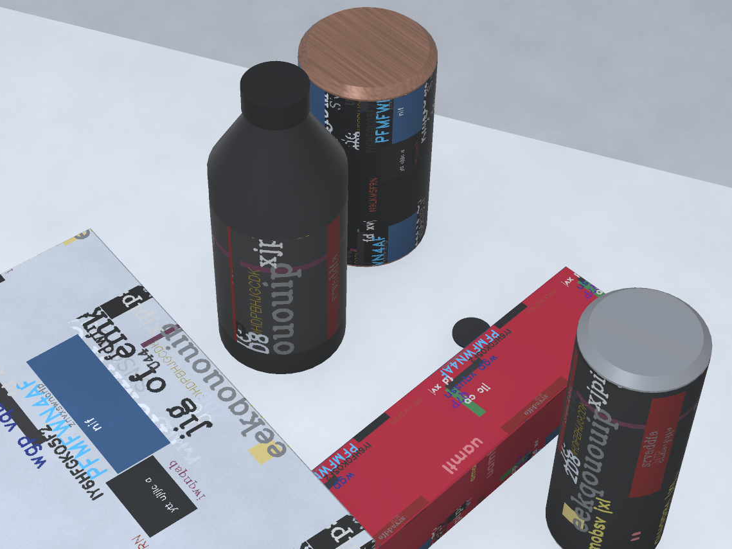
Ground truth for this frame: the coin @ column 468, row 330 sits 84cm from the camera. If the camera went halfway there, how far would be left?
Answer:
42cm
